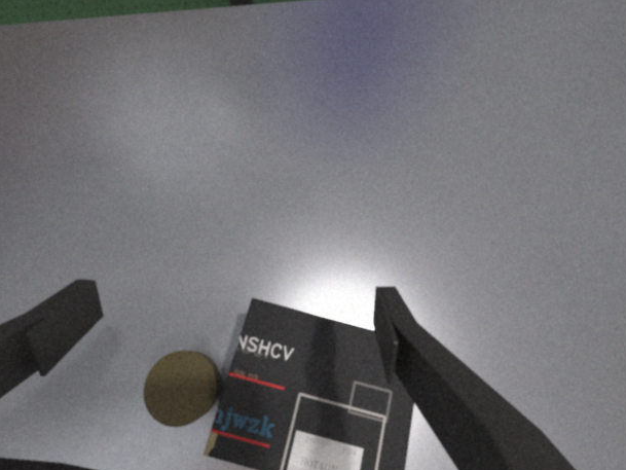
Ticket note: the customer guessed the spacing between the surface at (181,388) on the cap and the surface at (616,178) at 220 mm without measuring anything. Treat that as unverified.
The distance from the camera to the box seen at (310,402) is 164 mm.
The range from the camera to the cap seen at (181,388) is 196 mm.
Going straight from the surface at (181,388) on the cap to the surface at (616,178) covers 346 mm.
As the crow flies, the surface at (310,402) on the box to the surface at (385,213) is 142 mm.
